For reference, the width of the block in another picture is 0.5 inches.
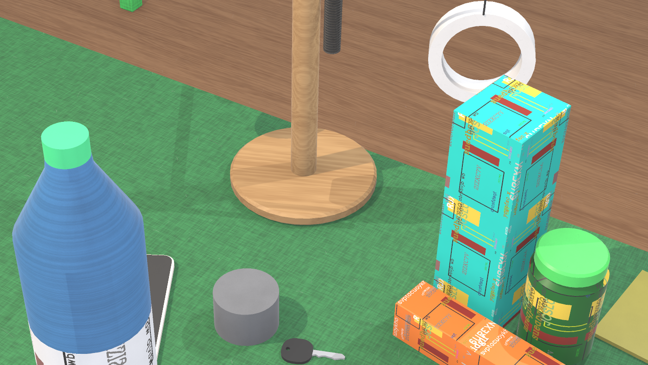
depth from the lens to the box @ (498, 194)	36.7 inches
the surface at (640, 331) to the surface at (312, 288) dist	11.9 inches
